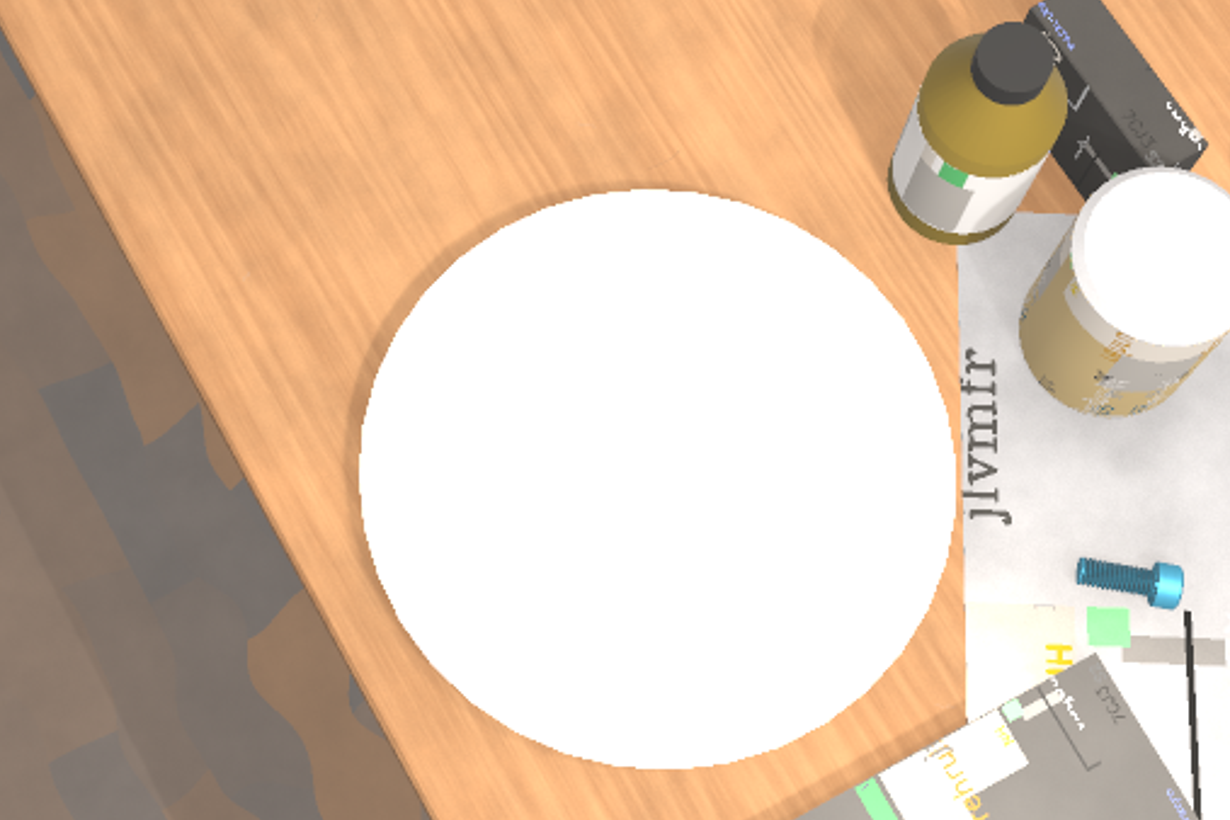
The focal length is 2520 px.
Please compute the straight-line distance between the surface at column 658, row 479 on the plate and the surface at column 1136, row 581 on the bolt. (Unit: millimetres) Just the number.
199
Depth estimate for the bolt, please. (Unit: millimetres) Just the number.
1029
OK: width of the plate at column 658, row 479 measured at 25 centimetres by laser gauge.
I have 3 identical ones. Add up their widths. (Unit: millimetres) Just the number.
750
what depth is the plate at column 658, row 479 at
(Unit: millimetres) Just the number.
1069
